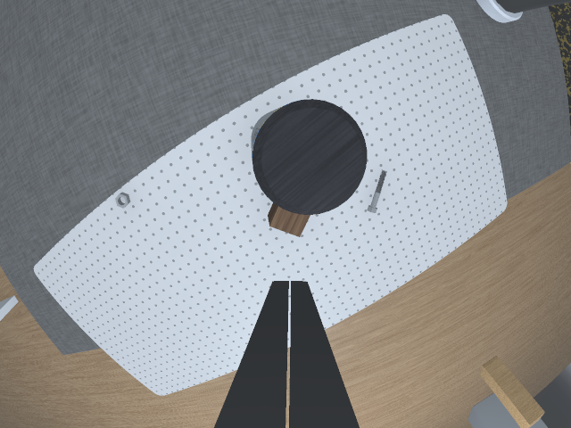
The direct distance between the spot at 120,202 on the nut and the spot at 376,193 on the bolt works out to 25.1 cm.
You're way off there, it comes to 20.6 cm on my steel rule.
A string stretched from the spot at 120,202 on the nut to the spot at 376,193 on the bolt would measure 20.6 cm.
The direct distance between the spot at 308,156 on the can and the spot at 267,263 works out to 15.1 cm.
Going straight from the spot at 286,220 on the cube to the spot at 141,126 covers 13 cm.
